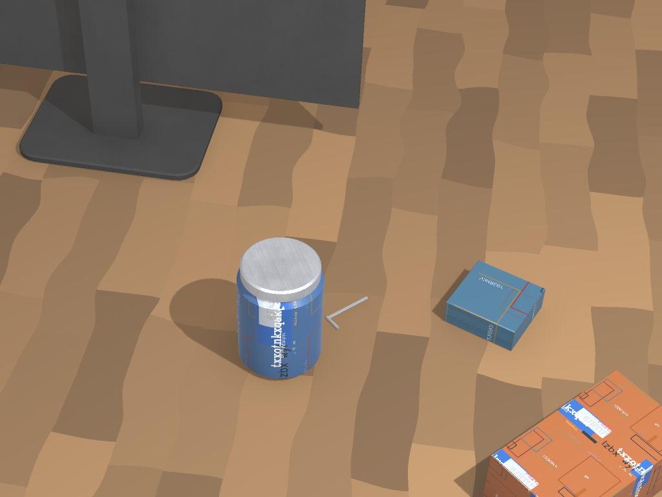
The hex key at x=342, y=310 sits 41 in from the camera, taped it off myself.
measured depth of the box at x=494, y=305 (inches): 40.3
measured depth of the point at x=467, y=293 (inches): 40.6
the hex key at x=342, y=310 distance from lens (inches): 41
